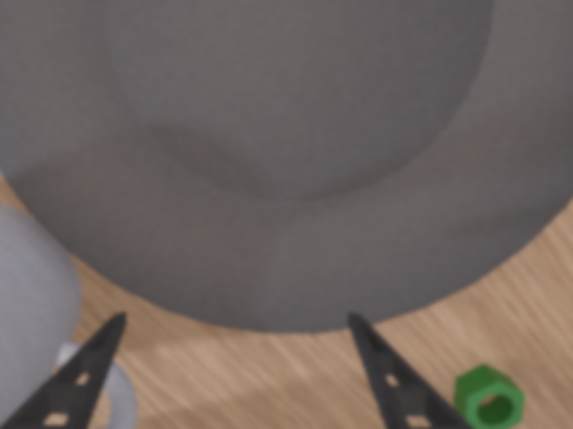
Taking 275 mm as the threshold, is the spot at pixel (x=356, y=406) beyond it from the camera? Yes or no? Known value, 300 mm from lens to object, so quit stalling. Yes.
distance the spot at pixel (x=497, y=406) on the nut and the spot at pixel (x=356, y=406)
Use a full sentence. The 3D distance between the spot at pixel (x=497, y=406) on the nut and the spot at pixel (x=356, y=406) comes to 78 mm.
